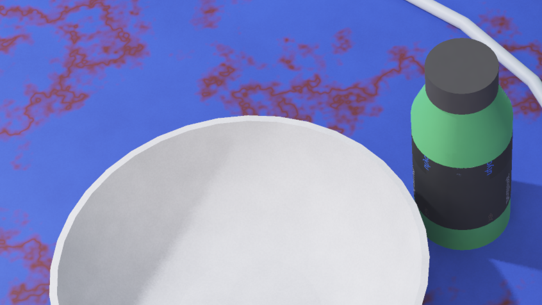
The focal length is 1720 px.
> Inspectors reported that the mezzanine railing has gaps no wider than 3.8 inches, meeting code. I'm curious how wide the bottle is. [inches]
Approx. 1.6 inches
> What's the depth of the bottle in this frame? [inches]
Approx. 27.6 inches
